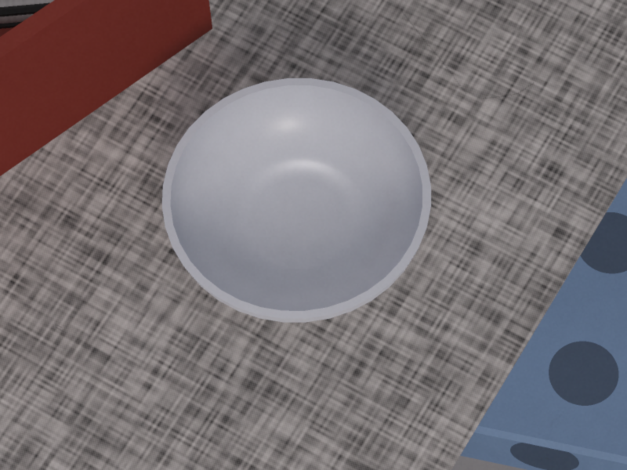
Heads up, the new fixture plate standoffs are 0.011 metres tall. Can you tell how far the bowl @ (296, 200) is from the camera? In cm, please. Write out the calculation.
Real size ≈ 9.6 cm
Edges: (162, 200), (430, 200)
Size in pixels = 430 − 162 = 268 px
Focal length ≈ 2640 px
Distance from the camera = focal length × real size ÷ size in pixels = 2640 × 9.6 ÷ 268 = 94.6 cm
